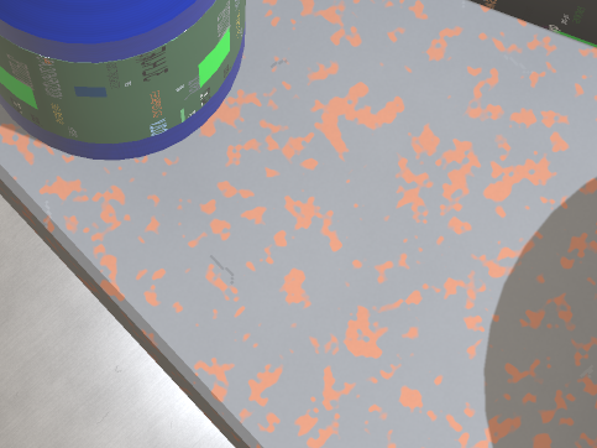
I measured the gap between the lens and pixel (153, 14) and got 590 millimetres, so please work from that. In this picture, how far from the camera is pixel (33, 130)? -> 687 millimetres
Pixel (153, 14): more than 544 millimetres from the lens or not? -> yep
